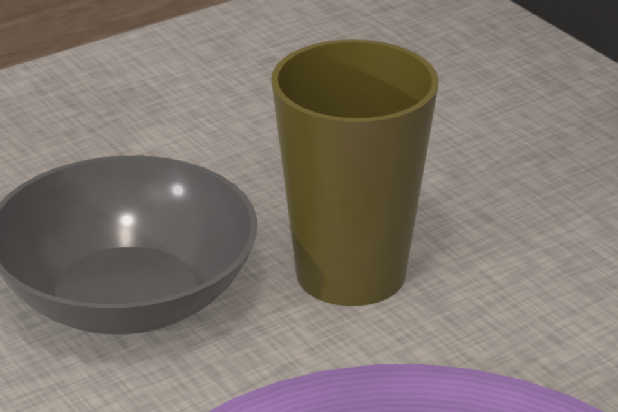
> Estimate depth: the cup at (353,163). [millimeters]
roughly 786 millimeters
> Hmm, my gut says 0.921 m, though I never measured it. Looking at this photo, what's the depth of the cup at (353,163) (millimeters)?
roughly 786 millimeters
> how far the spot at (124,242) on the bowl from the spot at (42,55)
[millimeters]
roughly 1481 millimeters
